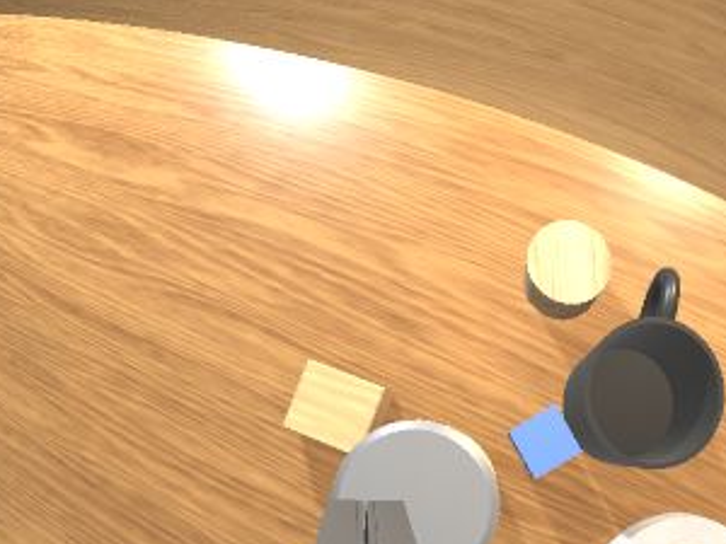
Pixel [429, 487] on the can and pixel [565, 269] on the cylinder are 15 cm apart.
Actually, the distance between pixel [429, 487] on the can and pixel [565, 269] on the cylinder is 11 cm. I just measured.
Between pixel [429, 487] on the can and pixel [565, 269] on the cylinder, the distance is 11 cm.
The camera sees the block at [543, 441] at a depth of 24 cm.
